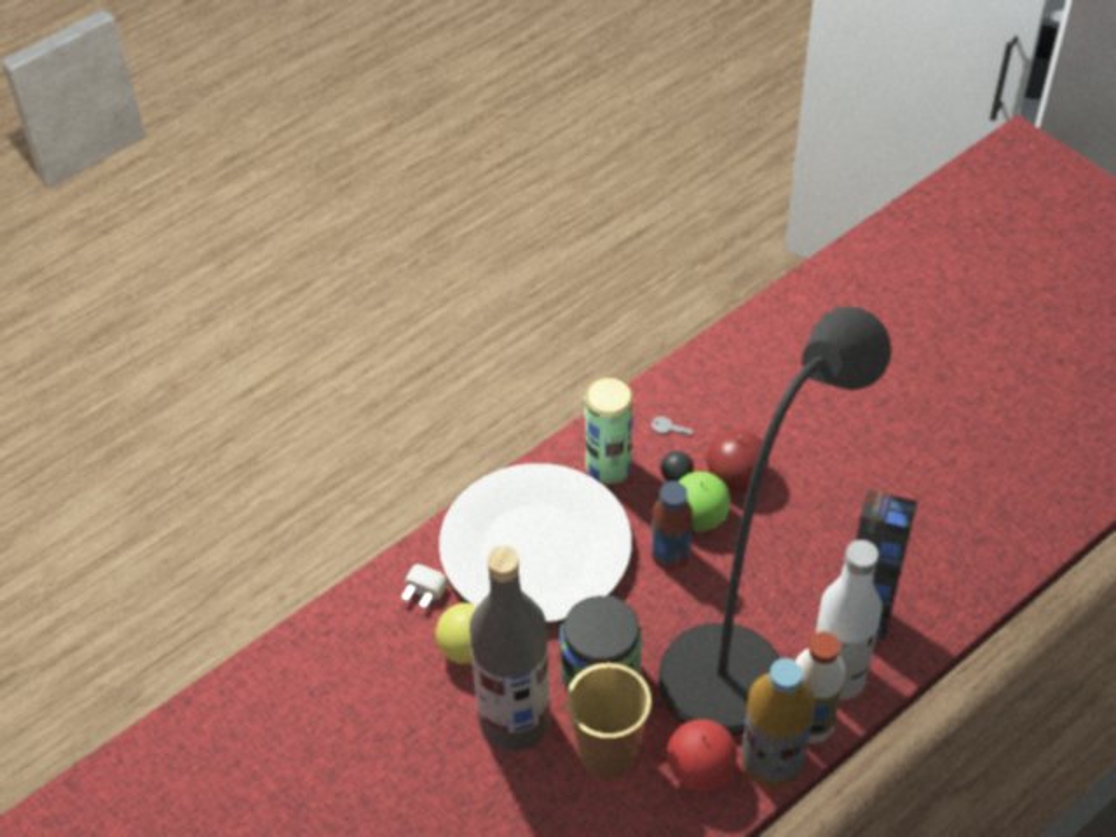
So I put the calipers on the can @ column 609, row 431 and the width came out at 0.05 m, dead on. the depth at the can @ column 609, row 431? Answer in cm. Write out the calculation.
True size = 5.0 cm (from the question)
Edge pixels: (586, 431), (632, 431)
Size in the image = 632 - 586 = 46 px
Focal length ≈ 1810 px
Depth = focal length × true size / size in the image = 1810 × 5.0 / 46 = 196.7 cm
